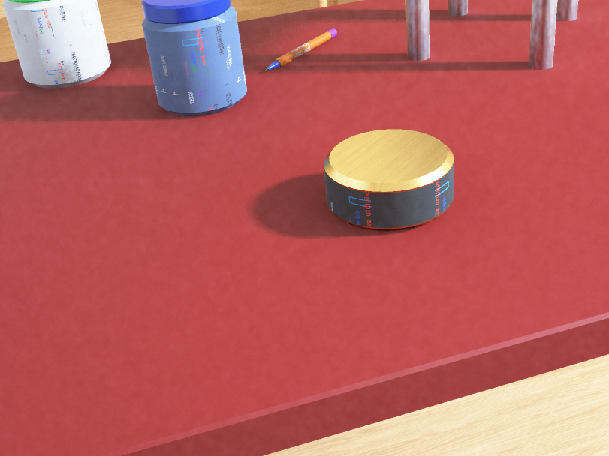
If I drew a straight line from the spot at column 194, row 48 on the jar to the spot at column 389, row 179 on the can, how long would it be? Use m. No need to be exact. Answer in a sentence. Going straight from the spot at column 194, row 48 on the jar to the spot at column 389, row 179 on the can covers 0.25 m.
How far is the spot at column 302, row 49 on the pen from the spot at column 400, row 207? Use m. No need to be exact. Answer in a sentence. From the spot at column 302, row 49 on the pen to the spot at column 400, row 207 it is 0.35 m.
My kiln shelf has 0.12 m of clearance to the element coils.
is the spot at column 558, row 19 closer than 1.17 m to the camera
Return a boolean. true
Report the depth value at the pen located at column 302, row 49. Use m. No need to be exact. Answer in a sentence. The pen located at column 302, row 49 has a depth from the camera of 0.79 m.
